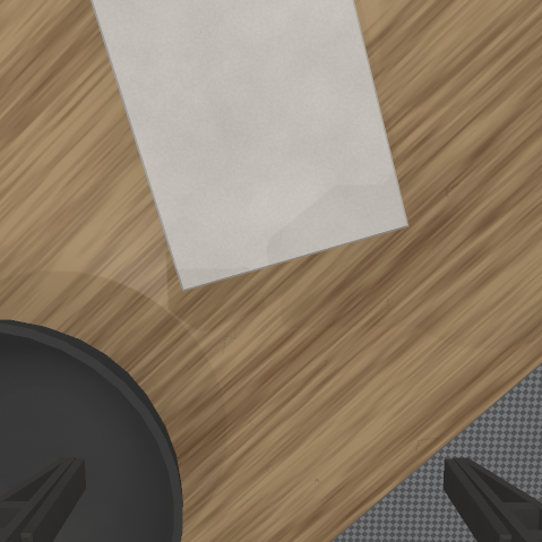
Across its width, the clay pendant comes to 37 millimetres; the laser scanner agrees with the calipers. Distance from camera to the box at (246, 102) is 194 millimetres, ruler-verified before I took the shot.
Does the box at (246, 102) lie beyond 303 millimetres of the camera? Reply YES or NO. NO
